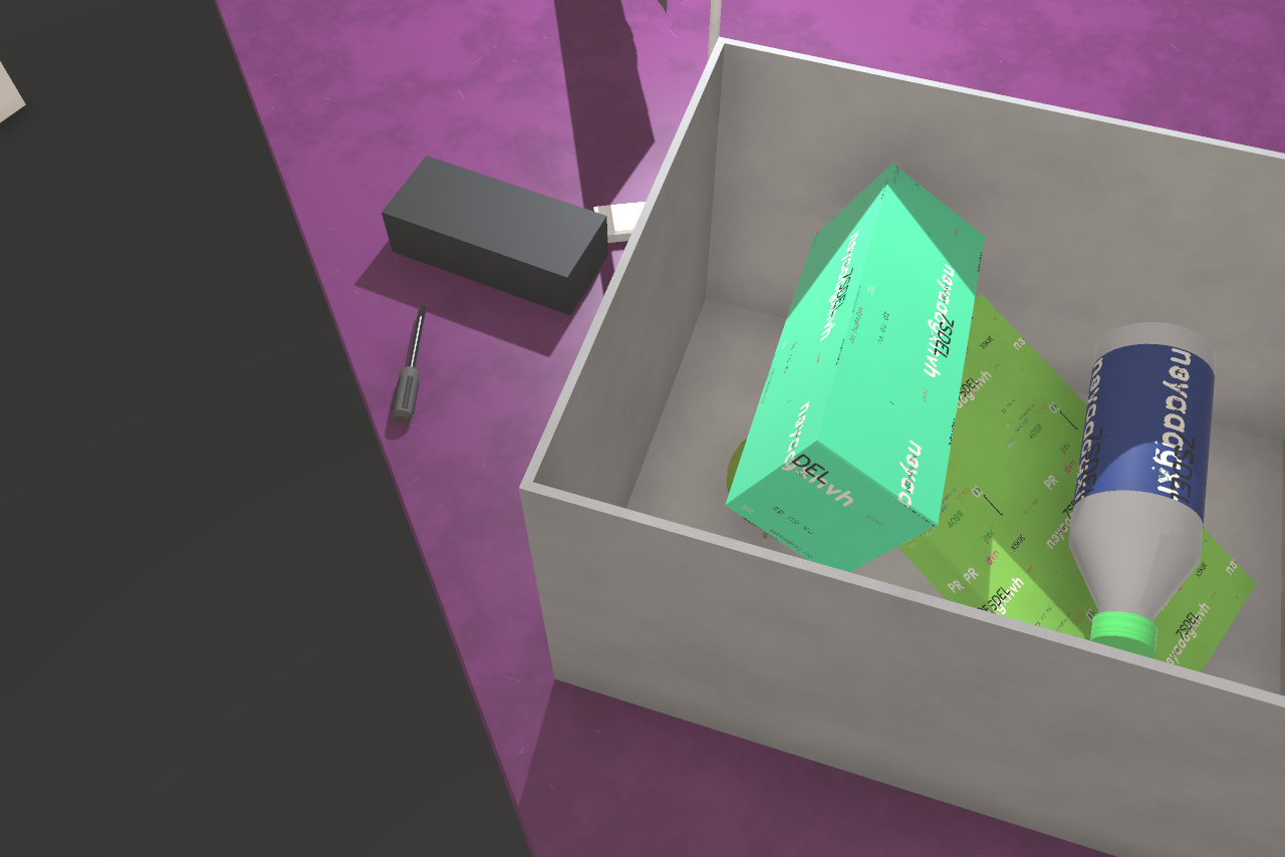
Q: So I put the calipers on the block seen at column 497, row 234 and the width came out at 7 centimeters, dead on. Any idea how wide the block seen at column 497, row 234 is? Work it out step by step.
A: Physical size ≈ 7.0 cm (as stated)
There's nothing to calculate: the width is 7.0 cm.
